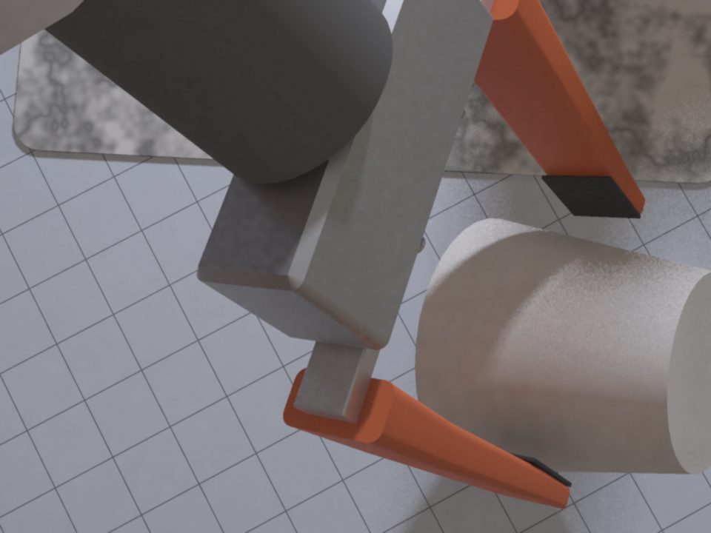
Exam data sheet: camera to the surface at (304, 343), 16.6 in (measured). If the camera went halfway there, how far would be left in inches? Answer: 8.3 in
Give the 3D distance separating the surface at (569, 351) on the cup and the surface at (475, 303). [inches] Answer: 1.3 in
